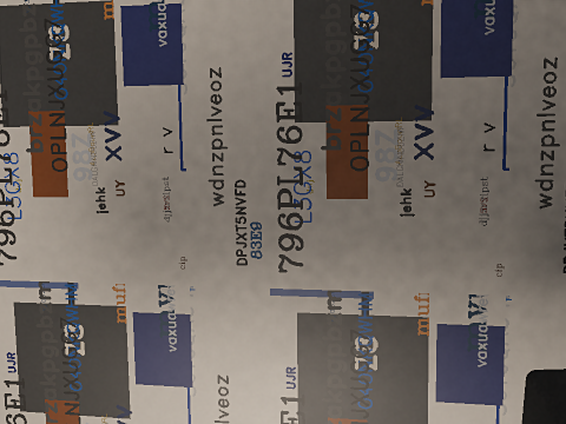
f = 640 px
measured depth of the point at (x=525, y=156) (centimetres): 12.8
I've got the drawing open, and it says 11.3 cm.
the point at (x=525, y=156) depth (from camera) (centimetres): 11.3
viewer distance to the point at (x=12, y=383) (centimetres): 13.9
